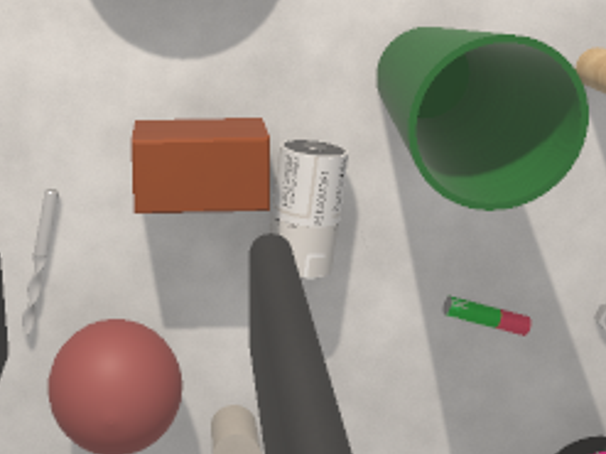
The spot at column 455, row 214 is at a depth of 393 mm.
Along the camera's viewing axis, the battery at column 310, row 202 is 357 mm out.
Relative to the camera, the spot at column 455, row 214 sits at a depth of 393 mm.
